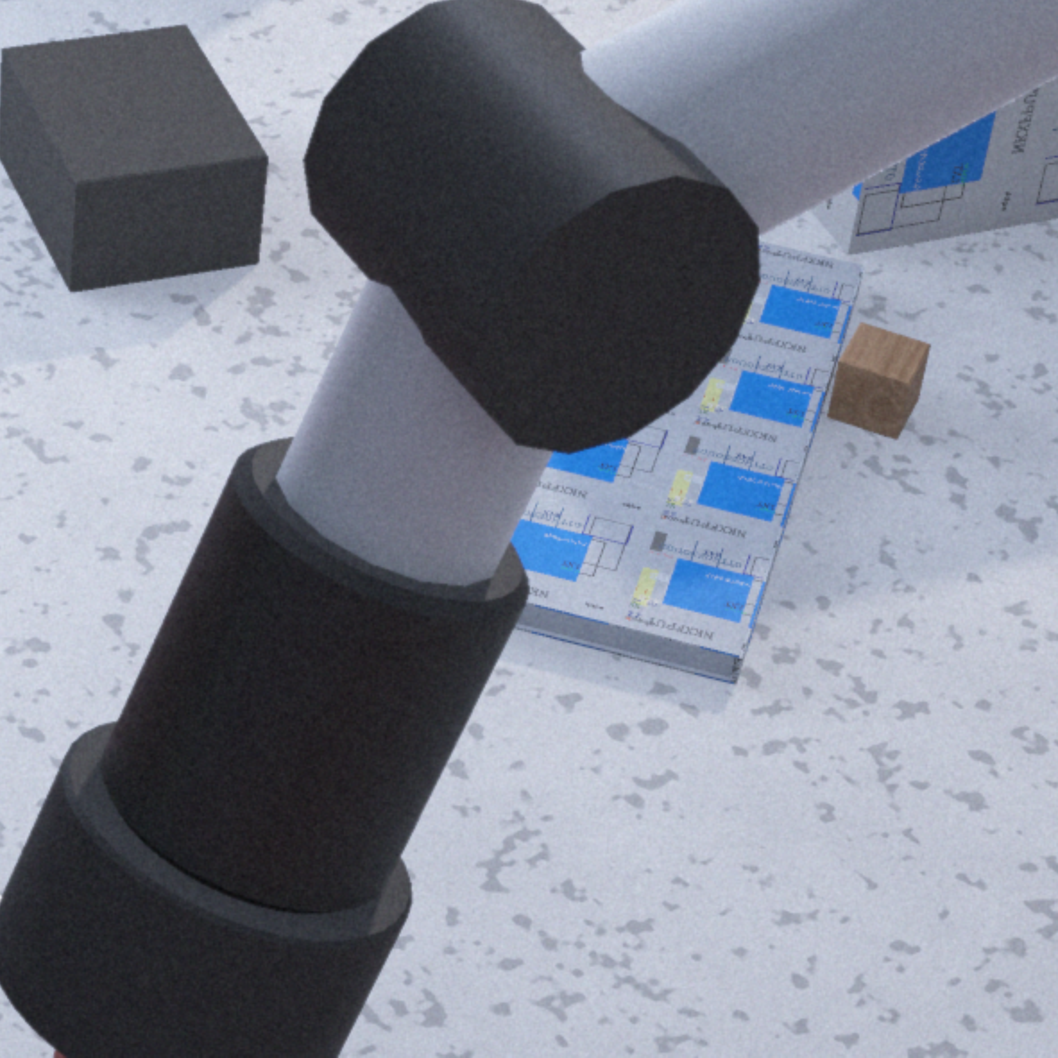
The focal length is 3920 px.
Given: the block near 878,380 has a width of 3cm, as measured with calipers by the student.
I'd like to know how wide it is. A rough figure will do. 3cm wide.
